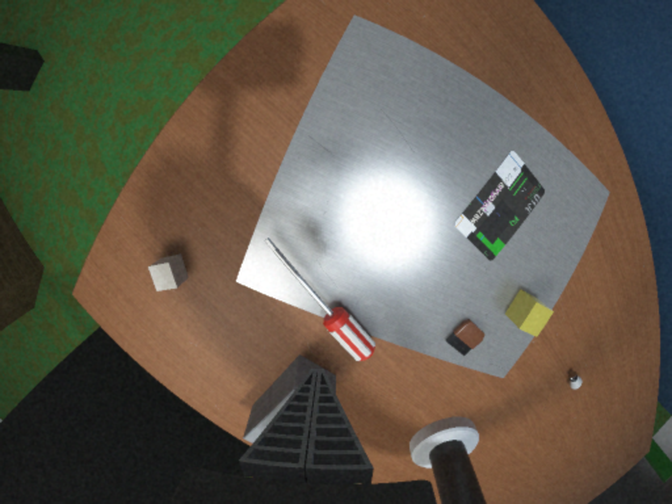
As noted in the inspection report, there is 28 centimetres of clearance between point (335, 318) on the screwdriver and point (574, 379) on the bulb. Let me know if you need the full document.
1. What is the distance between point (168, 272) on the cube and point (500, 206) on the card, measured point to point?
23.7 centimetres.
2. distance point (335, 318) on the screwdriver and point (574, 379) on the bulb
28 centimetres.
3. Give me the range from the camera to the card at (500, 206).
19 centimetres.
